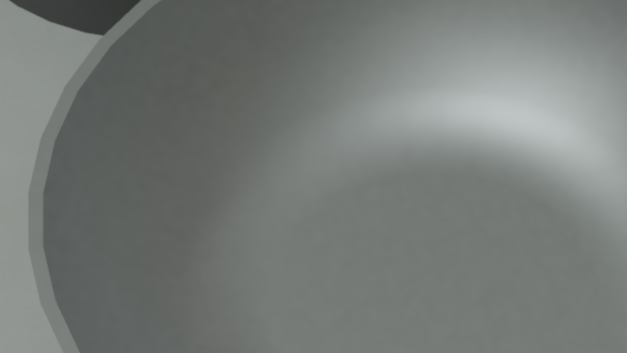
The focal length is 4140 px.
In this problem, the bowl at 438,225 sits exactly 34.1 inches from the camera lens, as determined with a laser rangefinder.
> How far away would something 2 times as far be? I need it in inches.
68.2
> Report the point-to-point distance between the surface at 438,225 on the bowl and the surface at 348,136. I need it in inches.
1.2
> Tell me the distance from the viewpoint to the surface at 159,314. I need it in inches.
33.2
